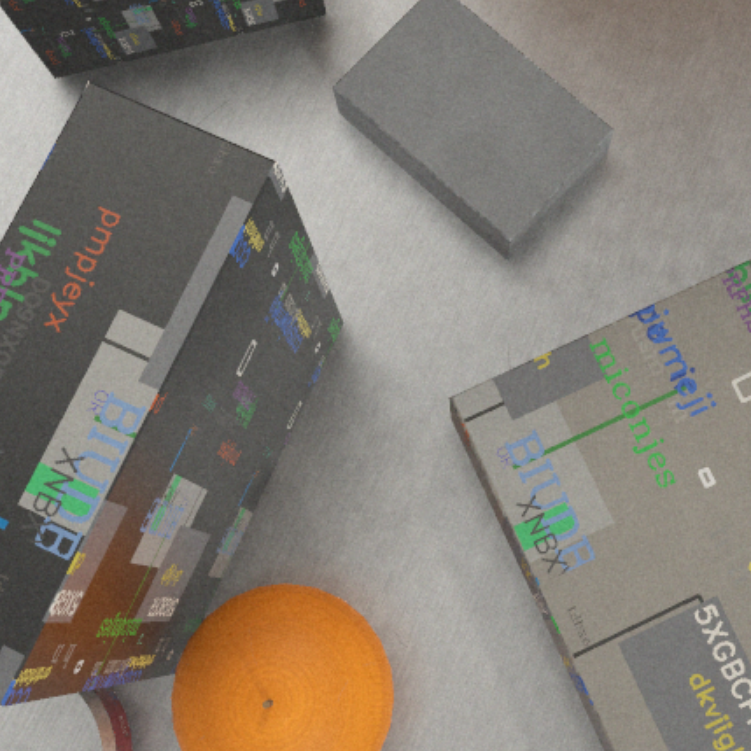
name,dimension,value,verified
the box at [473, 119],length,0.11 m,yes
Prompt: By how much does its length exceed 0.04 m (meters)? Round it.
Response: 0.07

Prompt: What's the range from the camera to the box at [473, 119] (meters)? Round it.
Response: 0.62

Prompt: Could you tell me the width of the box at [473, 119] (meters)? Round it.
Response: 0.07

